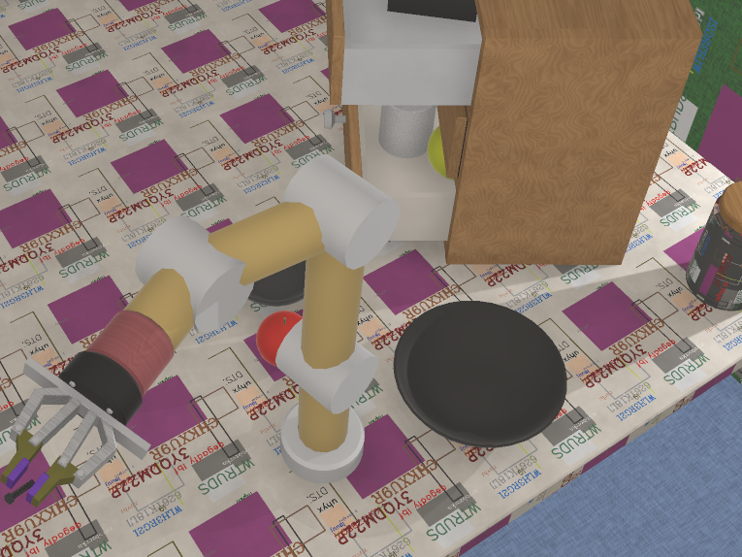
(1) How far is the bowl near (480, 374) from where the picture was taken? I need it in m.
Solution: ~1.26 m.
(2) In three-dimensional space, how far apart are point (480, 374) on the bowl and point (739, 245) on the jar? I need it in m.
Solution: ~0.32 m.
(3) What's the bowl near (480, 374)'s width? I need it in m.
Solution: ~0.19 m.
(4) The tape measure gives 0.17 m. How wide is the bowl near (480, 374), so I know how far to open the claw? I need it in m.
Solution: 0.17 m.
